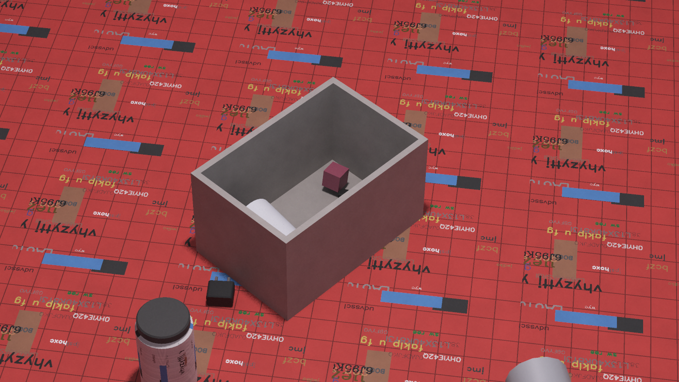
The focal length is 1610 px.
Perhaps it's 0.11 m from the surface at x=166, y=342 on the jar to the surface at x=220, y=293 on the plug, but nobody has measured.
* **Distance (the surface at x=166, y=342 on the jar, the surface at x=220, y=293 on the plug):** 0.22 m
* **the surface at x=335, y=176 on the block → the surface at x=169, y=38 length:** 0.48 m
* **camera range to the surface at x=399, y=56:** 2.82 m
